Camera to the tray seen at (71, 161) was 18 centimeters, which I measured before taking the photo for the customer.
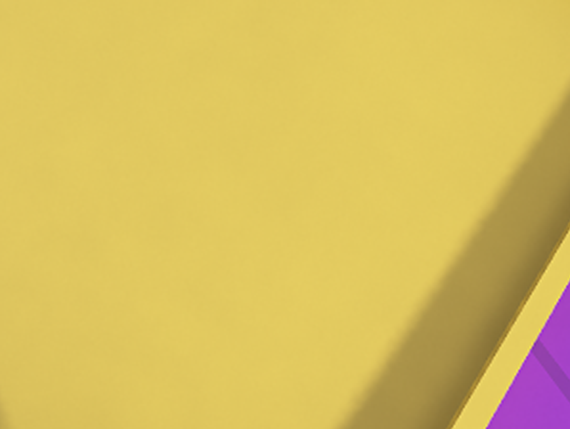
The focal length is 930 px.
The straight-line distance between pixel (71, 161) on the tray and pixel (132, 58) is 3.1 centimeters.
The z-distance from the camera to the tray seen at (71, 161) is 18 centimeters.
